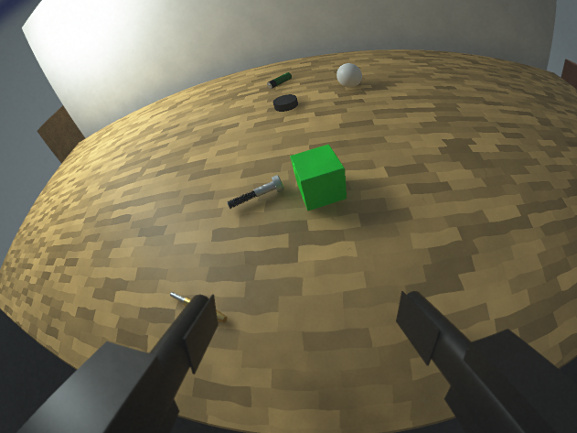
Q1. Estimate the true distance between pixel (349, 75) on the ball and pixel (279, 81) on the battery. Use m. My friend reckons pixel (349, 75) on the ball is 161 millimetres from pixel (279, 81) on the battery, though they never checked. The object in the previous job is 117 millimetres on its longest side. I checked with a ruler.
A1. 0.139m

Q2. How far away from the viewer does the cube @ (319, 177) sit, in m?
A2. 0.174m

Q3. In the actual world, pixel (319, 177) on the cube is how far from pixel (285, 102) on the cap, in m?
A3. 0.194m

